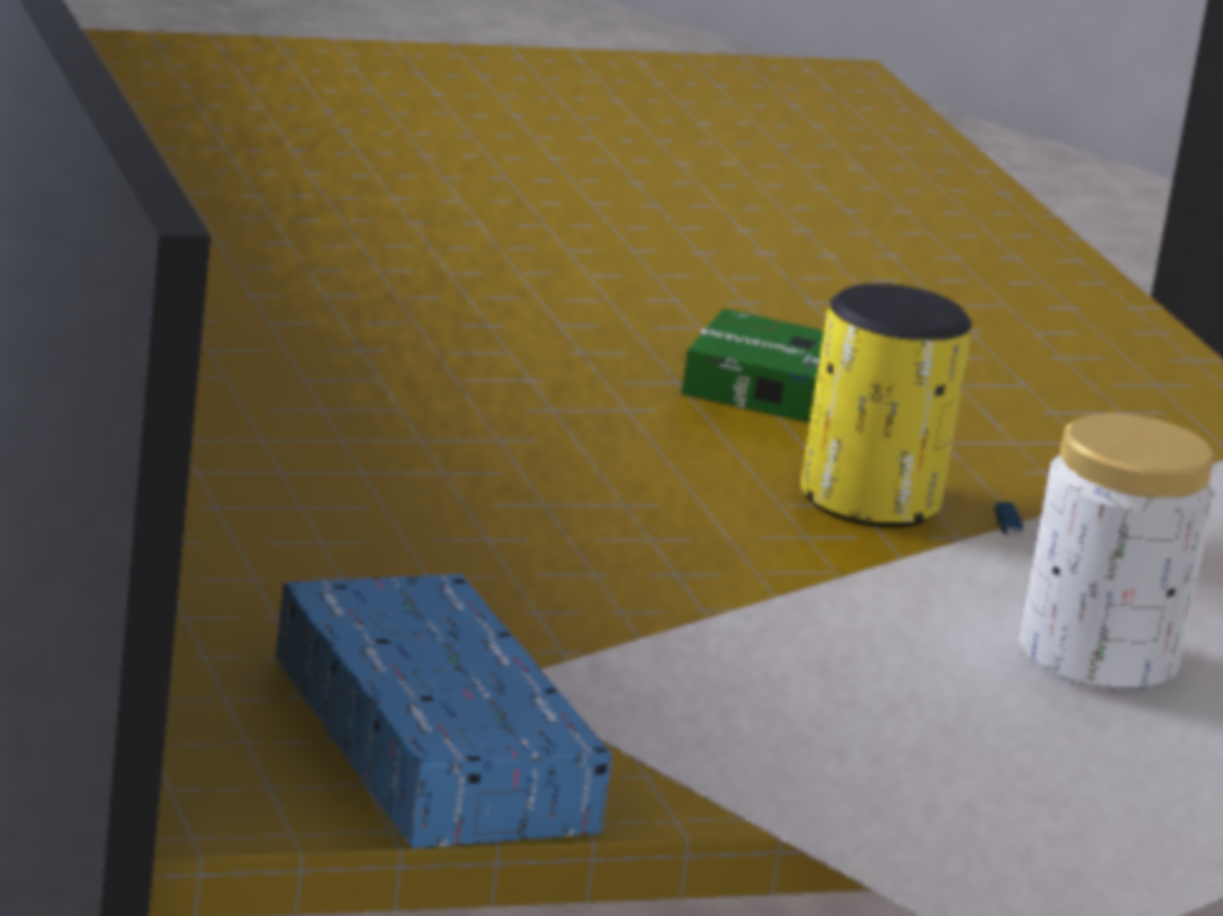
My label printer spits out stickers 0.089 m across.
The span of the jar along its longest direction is 0.13 m.
